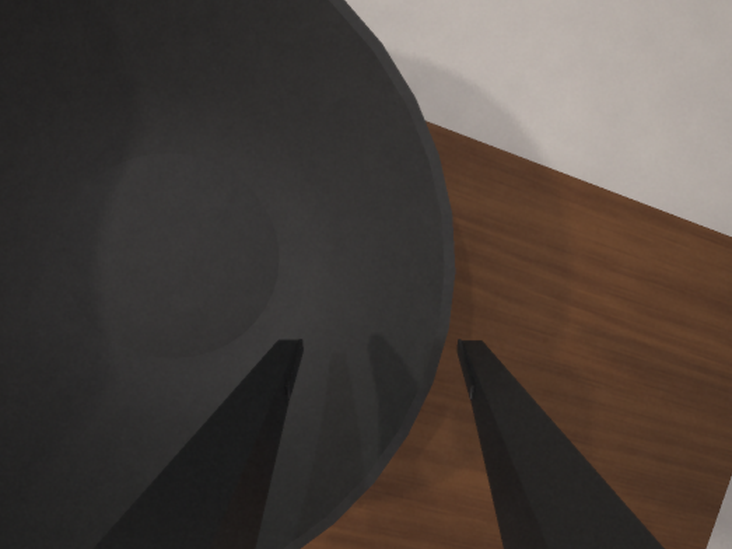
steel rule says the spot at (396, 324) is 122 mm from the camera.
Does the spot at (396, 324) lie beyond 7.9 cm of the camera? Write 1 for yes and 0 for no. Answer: 1
